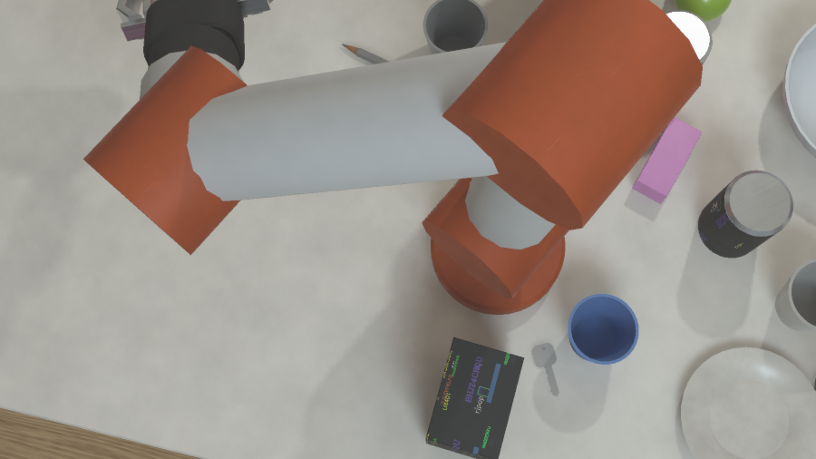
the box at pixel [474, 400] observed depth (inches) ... 40
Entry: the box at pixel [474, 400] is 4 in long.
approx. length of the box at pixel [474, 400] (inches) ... 4
